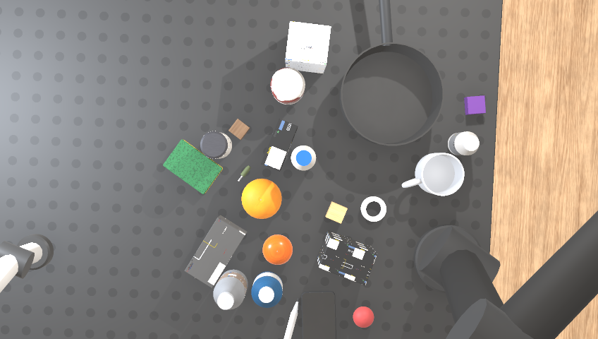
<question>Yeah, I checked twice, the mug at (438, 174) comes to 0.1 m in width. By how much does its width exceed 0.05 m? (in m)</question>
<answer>0.05</answer>
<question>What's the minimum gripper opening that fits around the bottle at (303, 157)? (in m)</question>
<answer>0.05</answer>
